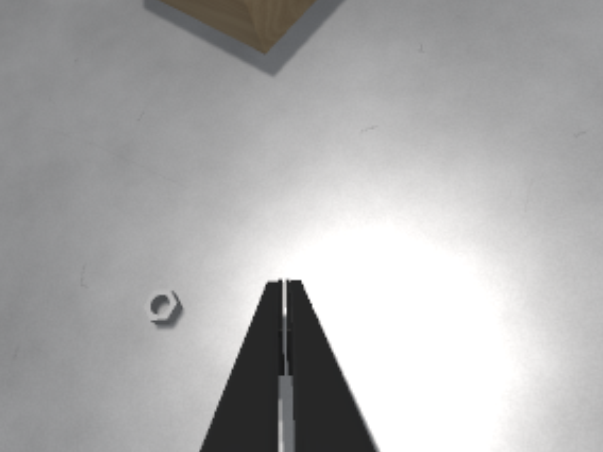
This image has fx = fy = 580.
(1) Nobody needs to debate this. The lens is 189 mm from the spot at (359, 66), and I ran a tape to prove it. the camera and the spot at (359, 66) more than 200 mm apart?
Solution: No.
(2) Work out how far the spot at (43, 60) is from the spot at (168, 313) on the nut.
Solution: 131 mm.
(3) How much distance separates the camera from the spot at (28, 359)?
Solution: 167 mm.
